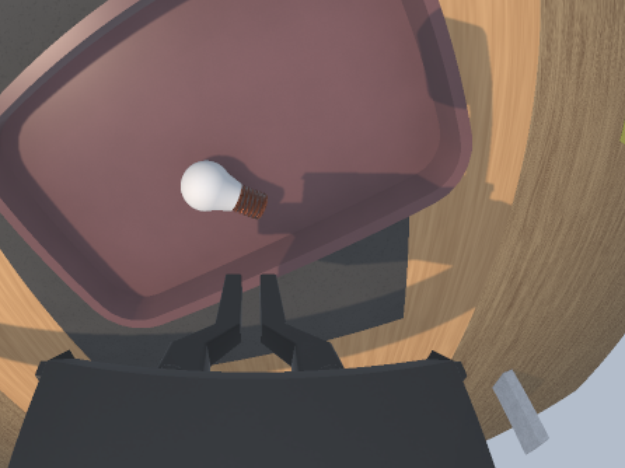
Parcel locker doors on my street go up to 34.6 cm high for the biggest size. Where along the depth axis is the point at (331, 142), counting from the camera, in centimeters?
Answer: I'd say 16.4 cm.
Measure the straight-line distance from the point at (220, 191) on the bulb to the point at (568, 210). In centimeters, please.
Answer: 162.1 cm or so.
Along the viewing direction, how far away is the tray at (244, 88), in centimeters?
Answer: The tray at (244, 88) sits about 13.9 cm away.
